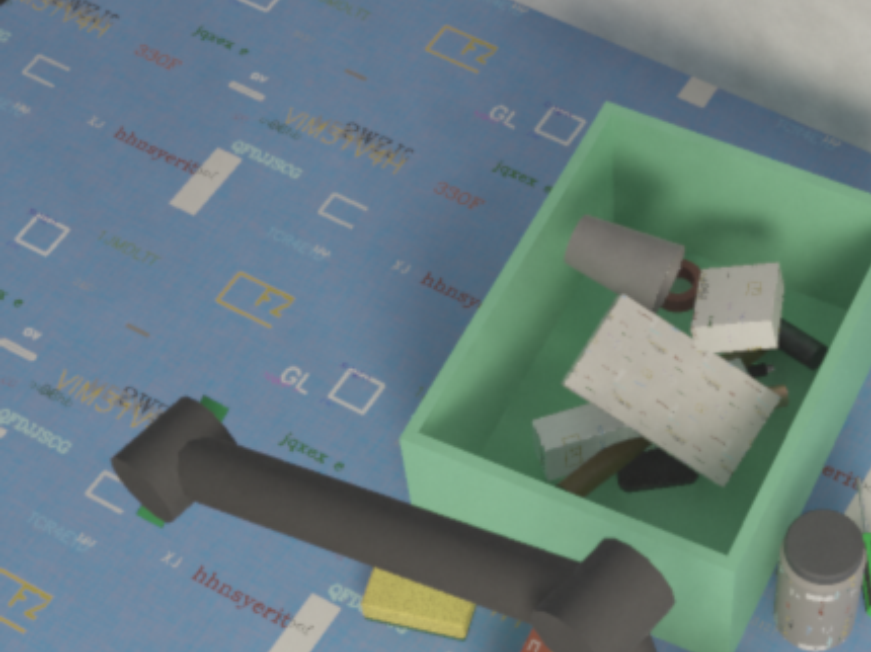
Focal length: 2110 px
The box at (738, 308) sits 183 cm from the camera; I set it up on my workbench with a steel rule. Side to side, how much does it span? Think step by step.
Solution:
Depth ≈ 183.0 cm (as stated)
Edges: (696, 311), (781, 304)
Size in pixels = √((781 - 696)² + (311 - 304)²) = 85 px
Actual size = depth × size in pixels / focal length = 183.0 × 85 / 2110 = 7.4 cm
